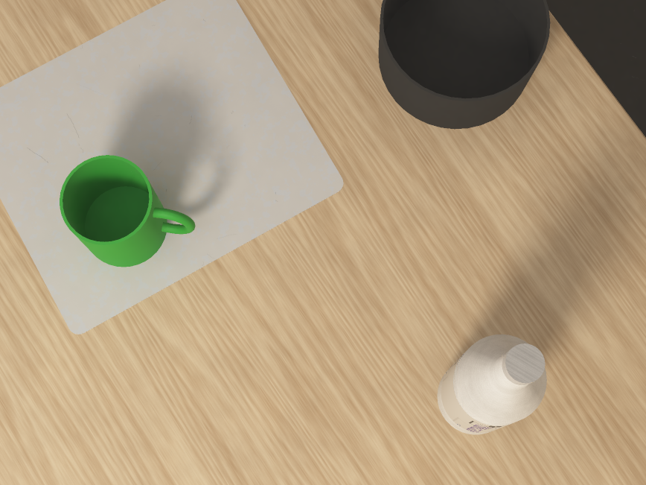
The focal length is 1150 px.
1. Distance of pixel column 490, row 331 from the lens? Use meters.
Pixel column 490, row 331 sits about 1.175 m away.
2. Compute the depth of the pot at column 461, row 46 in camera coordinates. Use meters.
That's 1.238 m.
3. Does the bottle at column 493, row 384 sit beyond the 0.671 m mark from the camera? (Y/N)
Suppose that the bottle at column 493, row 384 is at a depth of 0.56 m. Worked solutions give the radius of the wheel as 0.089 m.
N
